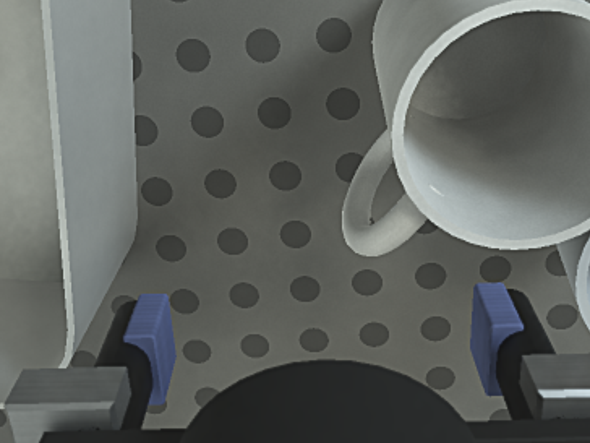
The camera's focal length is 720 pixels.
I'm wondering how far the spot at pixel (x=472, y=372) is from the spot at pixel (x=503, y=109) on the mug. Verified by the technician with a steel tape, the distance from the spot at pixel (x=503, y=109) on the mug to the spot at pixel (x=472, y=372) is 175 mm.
No need to estimate: it's 175 mm.
